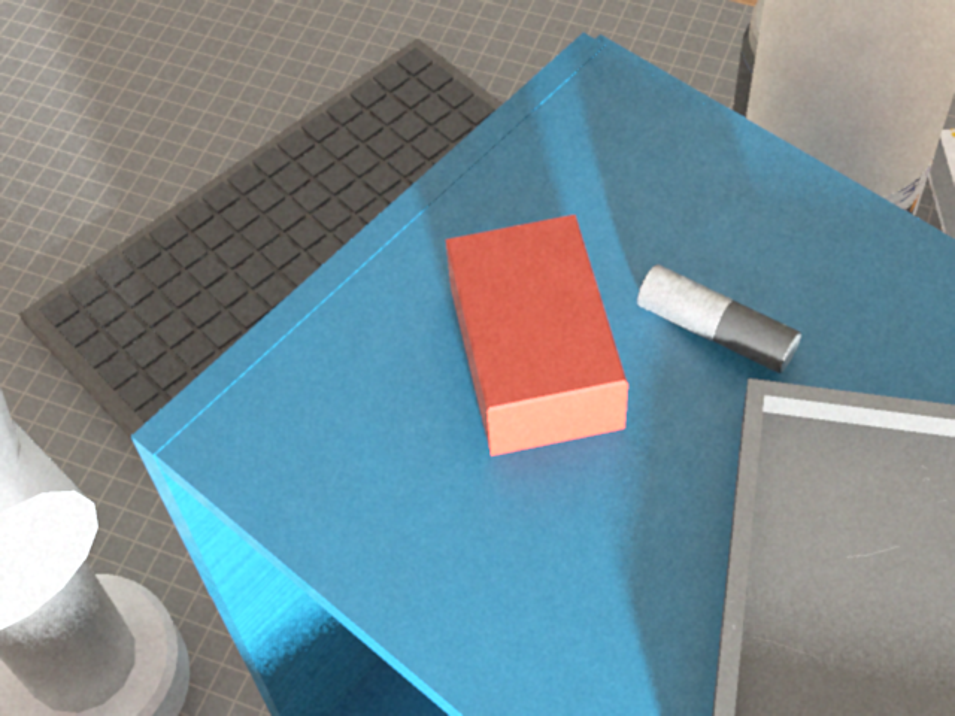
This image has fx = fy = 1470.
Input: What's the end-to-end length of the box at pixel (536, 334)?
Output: I make the box at pixel (536, 334) about 6.8cm.
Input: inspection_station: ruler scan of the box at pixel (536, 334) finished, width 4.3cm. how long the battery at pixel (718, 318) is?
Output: 5.1cm end to end.
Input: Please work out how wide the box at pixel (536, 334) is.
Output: It's 4.3cm, as stated.
